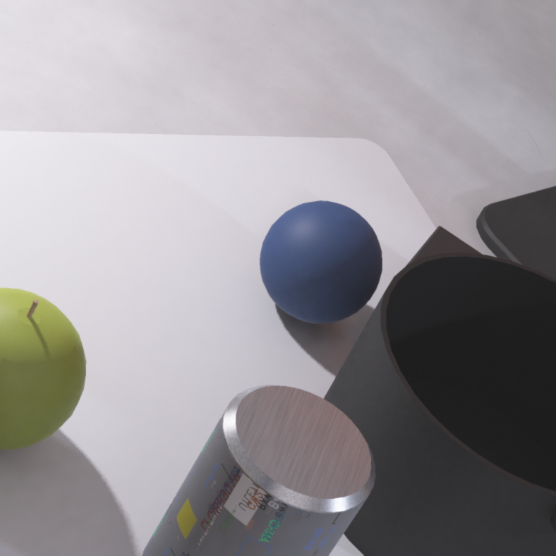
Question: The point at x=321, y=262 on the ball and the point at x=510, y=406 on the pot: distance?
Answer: 141 mm

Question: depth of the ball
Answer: 1148 mm

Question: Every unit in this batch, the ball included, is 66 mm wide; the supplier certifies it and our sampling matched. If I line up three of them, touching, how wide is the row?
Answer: 198 mm

